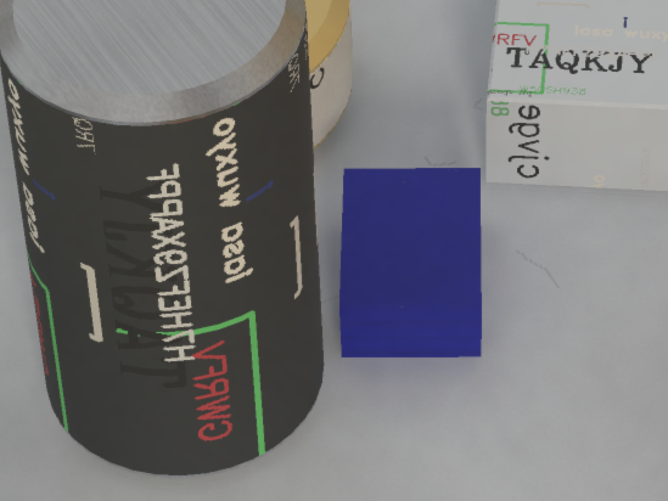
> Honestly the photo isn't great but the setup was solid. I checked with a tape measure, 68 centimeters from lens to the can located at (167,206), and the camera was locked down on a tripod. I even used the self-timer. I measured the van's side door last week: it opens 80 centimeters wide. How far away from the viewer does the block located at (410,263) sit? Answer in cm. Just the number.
76.9
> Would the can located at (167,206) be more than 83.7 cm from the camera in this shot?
no
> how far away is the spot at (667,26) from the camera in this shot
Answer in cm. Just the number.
80.7
